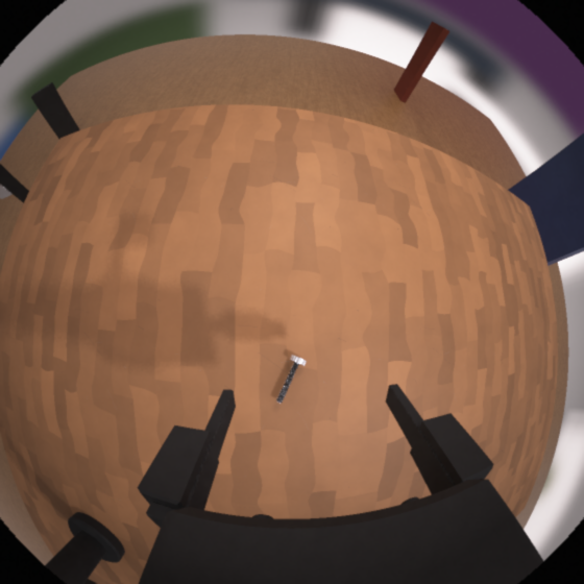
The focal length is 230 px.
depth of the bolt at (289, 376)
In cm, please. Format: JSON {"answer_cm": 18.7}
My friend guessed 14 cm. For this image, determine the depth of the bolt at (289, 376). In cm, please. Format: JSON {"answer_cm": 18.7}
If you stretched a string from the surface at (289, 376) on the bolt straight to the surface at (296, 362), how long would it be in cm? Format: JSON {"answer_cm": 1.4}
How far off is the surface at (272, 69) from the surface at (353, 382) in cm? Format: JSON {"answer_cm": 285.3}
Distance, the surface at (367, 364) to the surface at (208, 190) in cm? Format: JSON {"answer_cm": 24.7}
